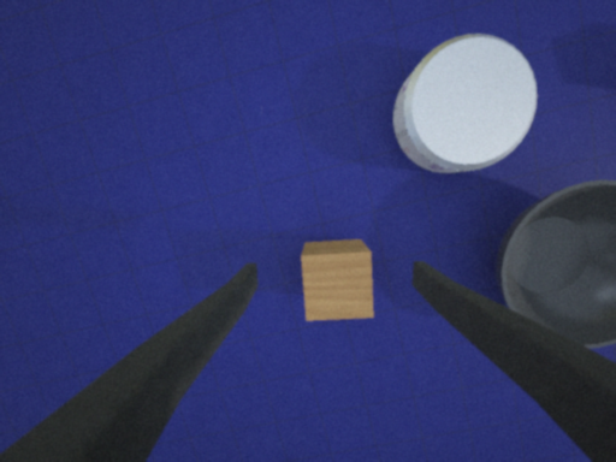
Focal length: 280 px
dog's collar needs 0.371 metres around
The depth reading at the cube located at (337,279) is 0.187 metres.
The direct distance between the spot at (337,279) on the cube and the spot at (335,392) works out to 0.131 metres.
